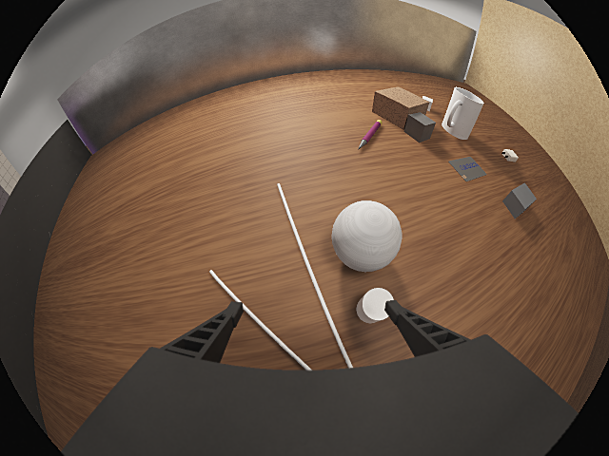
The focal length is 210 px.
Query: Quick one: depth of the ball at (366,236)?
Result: 16.5 centimeters
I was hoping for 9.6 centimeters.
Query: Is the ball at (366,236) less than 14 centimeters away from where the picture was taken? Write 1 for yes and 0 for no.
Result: 0
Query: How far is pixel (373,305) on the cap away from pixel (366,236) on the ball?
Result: 6.3 centimeters
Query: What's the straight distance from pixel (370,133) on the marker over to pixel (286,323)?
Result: 33.1 centimeters
